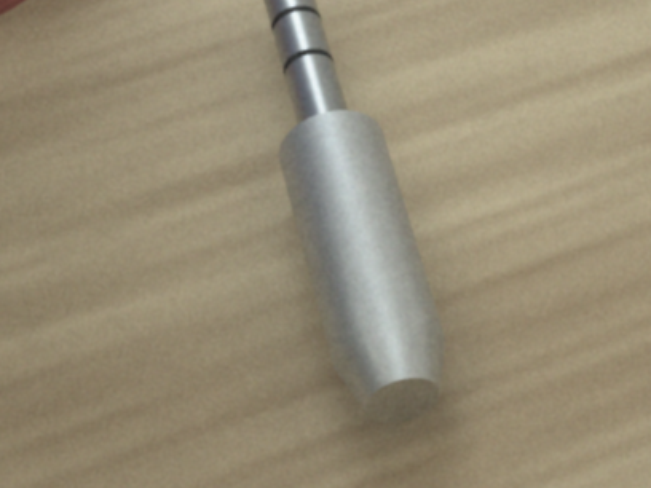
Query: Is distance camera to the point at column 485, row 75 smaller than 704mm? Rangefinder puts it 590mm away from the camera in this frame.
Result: yes
